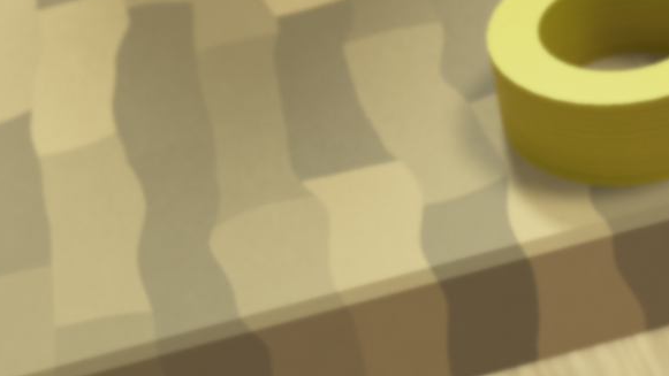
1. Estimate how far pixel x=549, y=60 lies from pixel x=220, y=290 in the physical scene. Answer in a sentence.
The 3D distance between pixel x=220, y=290 and pixel x=549, y=60 comes to 73 mm.
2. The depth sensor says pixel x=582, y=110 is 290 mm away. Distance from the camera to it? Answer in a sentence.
The camera sees pixel x=582, y=110 at a depth of 290 mm.
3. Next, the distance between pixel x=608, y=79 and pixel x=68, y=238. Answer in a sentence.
The 3D distance between pixel x=608, y=79 and pixel x=68, y=238 comes to 99 mm.
